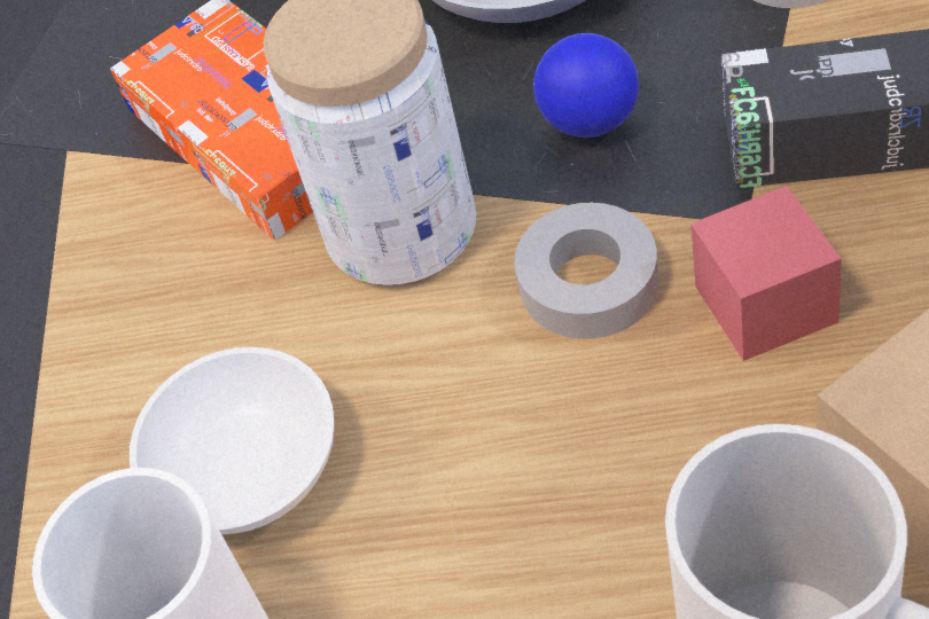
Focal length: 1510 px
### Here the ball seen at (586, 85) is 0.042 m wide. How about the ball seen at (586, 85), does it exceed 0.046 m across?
No

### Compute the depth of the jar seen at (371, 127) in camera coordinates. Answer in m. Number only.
0.535

